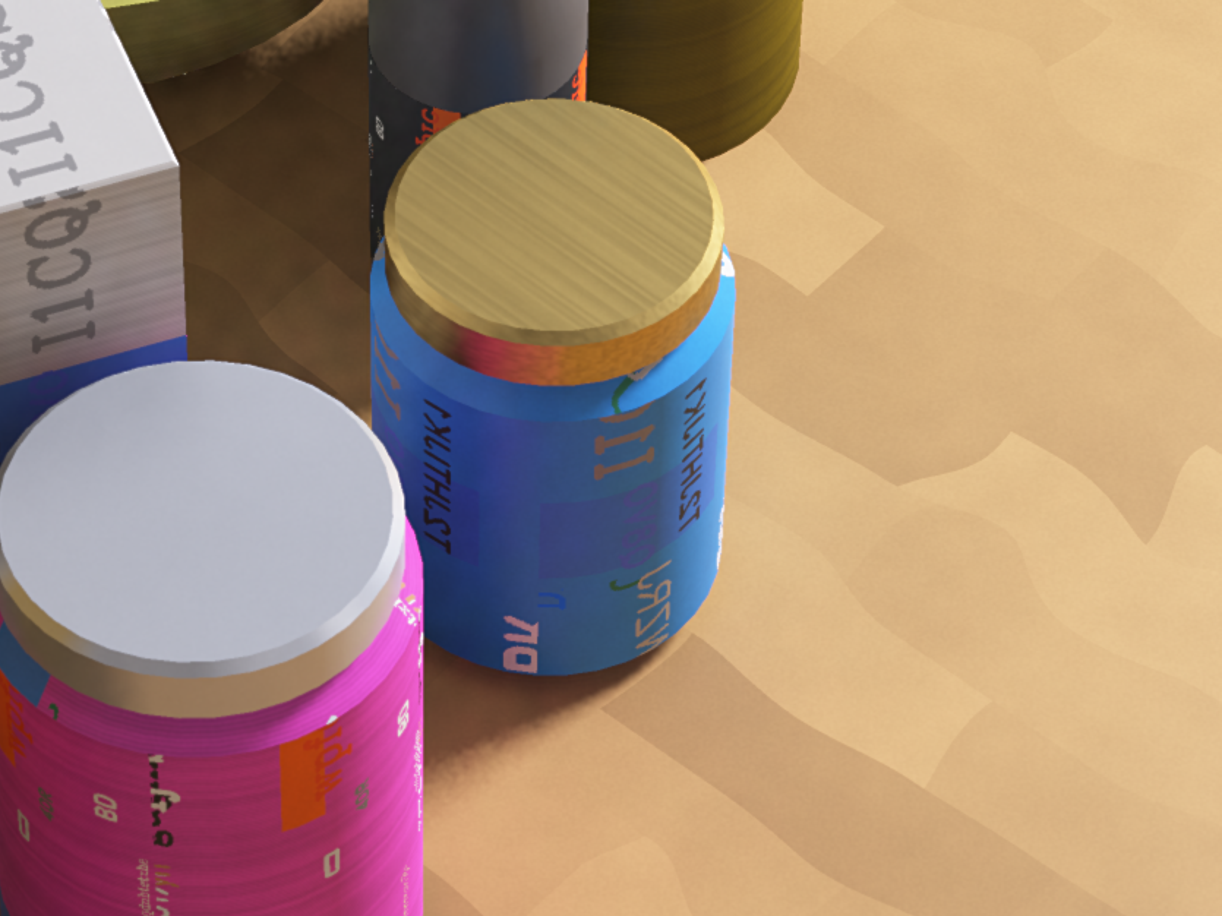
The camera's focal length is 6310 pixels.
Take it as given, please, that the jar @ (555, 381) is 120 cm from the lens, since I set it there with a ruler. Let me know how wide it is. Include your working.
Depth ≈ 120.0 cm, as given
Edge pixels: (372, 387), (729, 387)
Size in pixels = 729 - 372 = 357 px
Actual size = depth × size in pixels / focal length = 120.0 × 357 / 6310 = 6.8 cm
